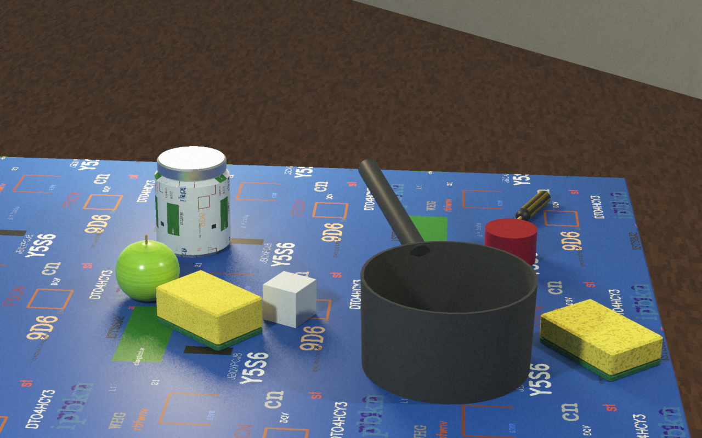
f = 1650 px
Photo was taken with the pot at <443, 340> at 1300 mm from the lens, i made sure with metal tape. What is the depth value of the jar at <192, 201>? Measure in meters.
1.56
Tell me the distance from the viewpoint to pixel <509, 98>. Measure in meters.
4.16
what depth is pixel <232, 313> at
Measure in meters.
1.4
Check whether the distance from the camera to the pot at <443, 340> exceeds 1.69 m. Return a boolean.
False
